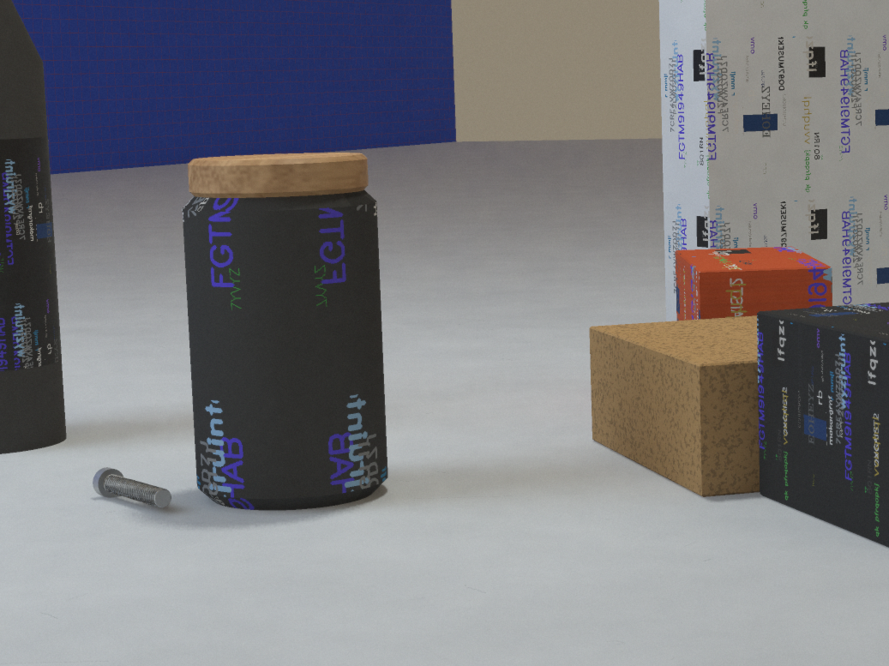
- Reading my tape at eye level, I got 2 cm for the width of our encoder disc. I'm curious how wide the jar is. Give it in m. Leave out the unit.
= 0.079
